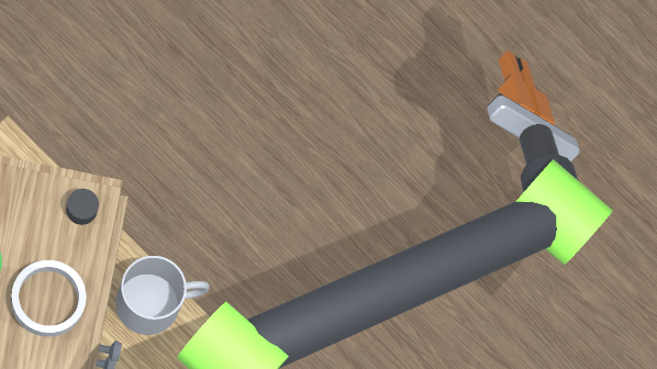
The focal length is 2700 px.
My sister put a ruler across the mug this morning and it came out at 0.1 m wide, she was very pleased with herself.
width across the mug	0.1 m
